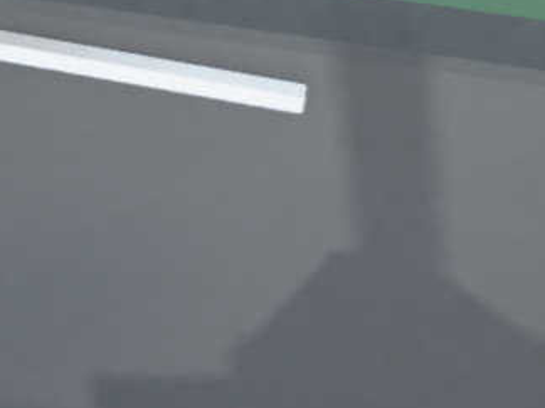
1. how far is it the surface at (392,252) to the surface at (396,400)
About 36 millimetres.
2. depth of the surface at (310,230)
About 167 millimetres.
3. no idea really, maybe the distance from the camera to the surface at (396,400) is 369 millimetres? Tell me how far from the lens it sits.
About 187 millimetres.
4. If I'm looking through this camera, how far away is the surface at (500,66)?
About 151 millimetres.
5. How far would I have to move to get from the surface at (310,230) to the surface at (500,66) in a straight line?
About 45 millimetres.
